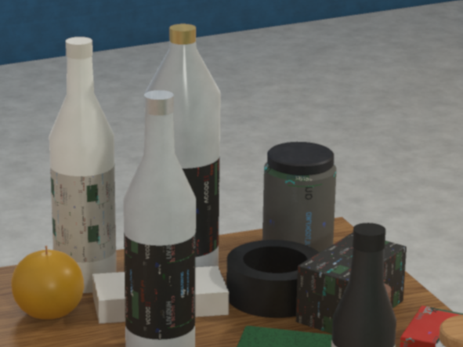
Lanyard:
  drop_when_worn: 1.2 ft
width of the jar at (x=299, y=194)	0.3 ft
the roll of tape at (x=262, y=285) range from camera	5.6 ft
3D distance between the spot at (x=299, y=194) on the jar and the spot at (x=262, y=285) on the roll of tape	0.5 ft
